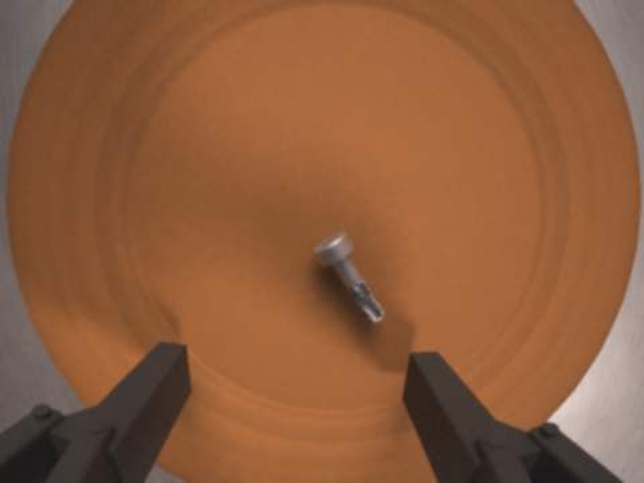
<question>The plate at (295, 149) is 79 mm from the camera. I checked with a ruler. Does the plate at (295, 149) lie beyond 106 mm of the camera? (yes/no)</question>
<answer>No</answer>
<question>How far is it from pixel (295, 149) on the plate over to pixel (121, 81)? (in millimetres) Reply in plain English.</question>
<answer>Measured point to point, pixel (295, 149) on the plate and pixel (121, 81) are 48 mm apart.</answer>
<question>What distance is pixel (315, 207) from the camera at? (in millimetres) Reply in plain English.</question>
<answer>The camera is separated from pixel (315, 207) by 82 mm.</answer>
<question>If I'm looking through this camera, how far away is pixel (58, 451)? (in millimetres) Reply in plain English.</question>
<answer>The camera is separated from pixel (58, 451) by 39 mm.</answer>
